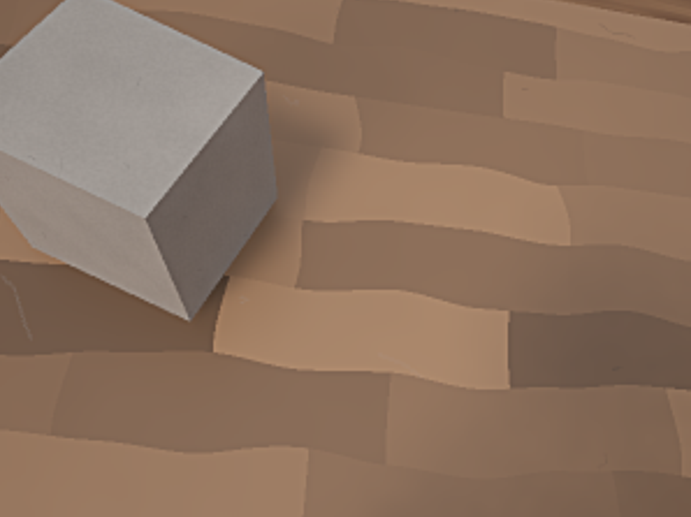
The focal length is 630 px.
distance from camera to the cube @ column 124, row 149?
About 0.146 meters.
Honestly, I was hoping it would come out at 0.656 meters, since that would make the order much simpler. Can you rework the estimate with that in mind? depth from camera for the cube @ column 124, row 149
About 0.146 meters.
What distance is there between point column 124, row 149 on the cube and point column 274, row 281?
About 0.054 meters.
